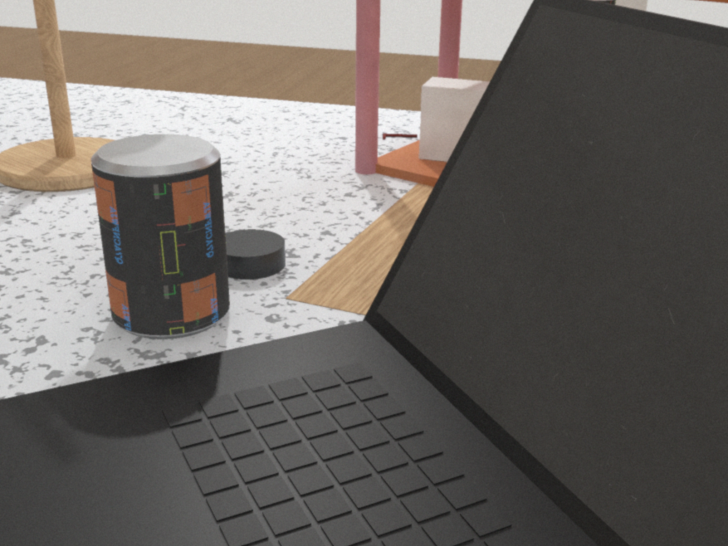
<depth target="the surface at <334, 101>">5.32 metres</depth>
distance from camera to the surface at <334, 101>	5.32 metres.
